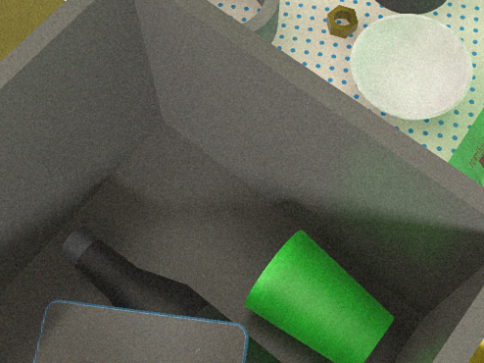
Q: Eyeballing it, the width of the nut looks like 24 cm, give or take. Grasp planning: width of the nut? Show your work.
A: Depth ≈ 67.8 cm
Opposite edges: (327, 17), (356, 26)
Span in the image = √((356 − 327)² + (26 − 17)²) = 30 px
Focal length ≈ 730 px
Actual span = depth × span in the image / focal length = 67.8 × 30 / 730 = 2.8 cm
